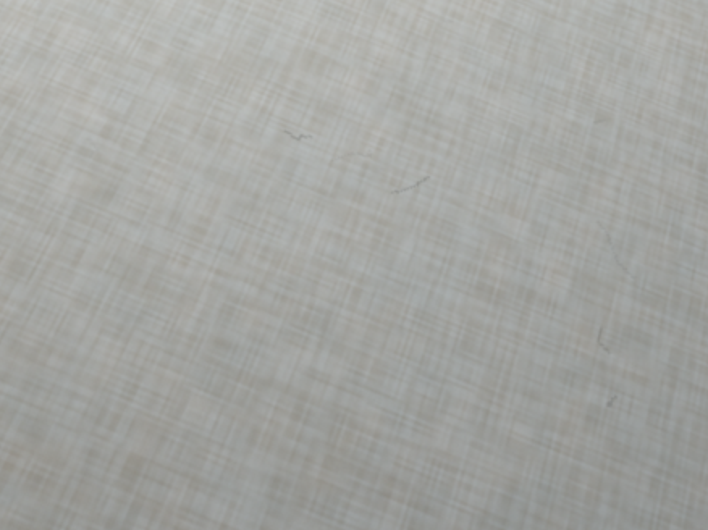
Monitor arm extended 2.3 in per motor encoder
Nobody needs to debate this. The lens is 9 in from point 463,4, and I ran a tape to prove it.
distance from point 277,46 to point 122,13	2 in.
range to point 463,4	9 in.
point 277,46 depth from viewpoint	8.2 in.
